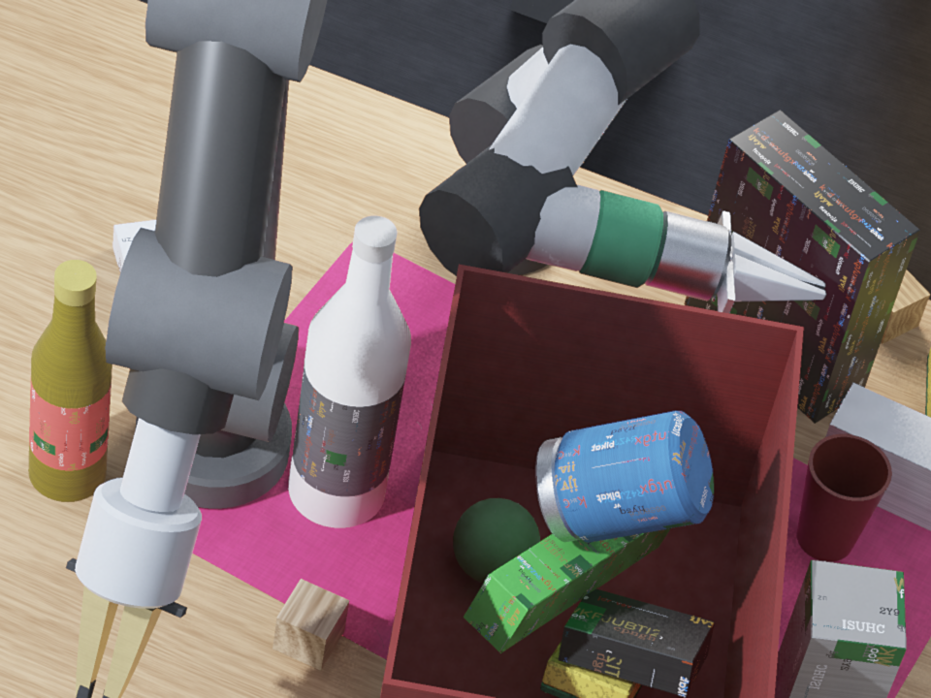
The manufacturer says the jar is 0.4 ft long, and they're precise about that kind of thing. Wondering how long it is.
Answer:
0.4 ft.
